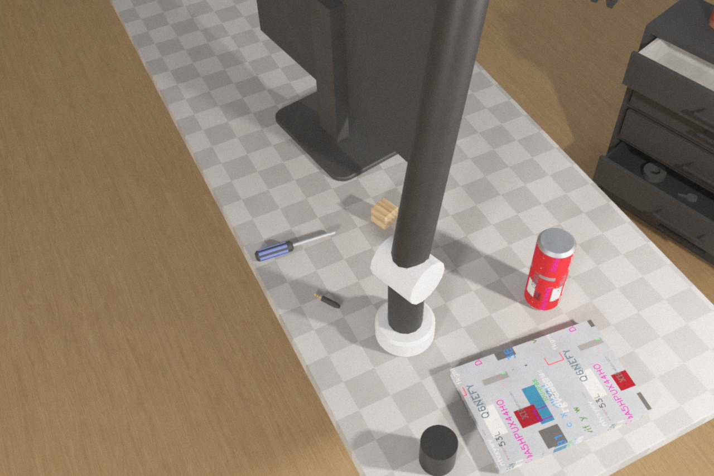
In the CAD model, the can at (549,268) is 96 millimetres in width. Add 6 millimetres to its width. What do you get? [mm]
102 millimetres

